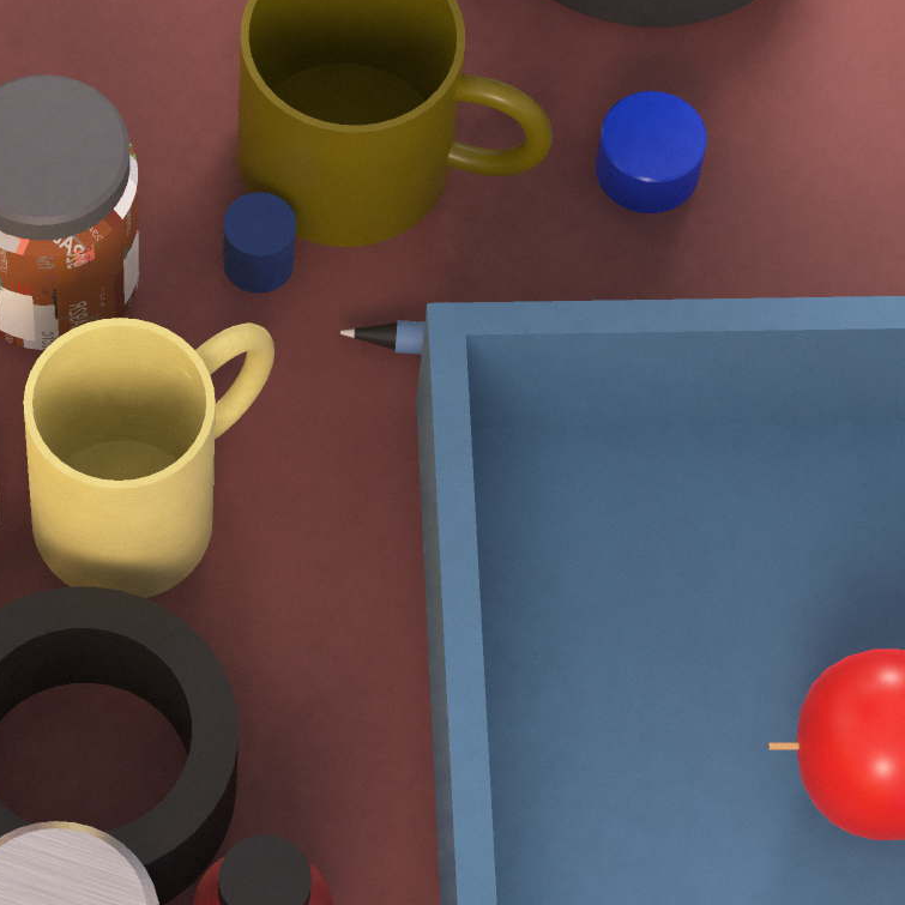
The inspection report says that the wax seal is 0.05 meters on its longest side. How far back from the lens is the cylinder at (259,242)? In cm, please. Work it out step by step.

True size ~ 3.7 cm
Edge pixels: (259, 193), (259, 293)
Apparent size = 293 - 193 = 100 px
Focal length ~ 4180 px
Depth = focal length * true size / apparent size = 4180 * 3.7 / 100 = 154.7 cm
